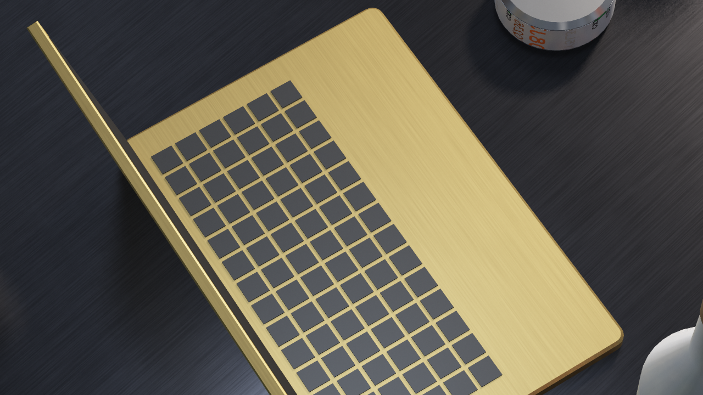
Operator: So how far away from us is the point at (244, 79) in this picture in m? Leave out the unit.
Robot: 1.56
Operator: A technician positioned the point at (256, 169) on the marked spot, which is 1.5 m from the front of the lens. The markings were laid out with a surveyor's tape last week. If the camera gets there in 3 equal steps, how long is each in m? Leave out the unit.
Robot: 0.5
